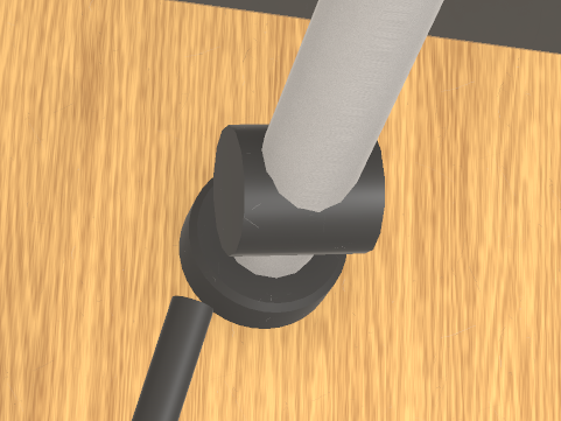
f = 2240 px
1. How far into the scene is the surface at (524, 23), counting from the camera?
86.9 inches
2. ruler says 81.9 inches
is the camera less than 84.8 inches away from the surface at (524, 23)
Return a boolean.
true
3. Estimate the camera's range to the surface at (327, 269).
45.8 inches
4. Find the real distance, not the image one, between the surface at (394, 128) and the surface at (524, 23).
33.9 inches
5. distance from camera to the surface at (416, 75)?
49.6 inches
